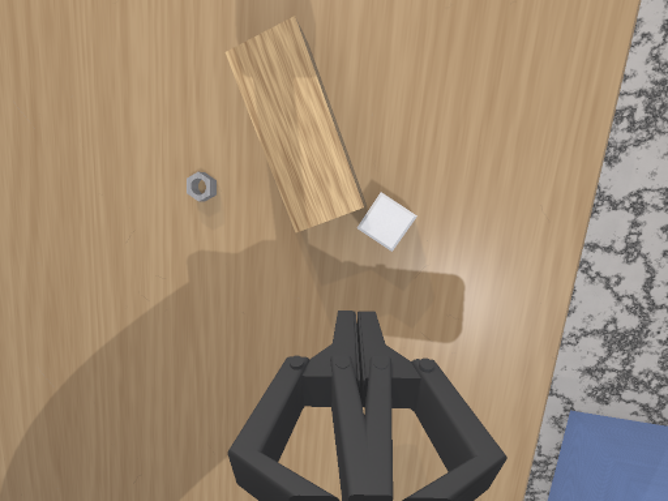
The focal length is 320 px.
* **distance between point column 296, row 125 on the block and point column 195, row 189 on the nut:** 2.7 in
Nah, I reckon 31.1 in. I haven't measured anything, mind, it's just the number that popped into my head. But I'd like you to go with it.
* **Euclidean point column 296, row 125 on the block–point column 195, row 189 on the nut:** 2.7 in
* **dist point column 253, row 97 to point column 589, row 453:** 51 in
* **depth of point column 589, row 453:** 37 in
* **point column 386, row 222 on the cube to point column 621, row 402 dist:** 52.9 in
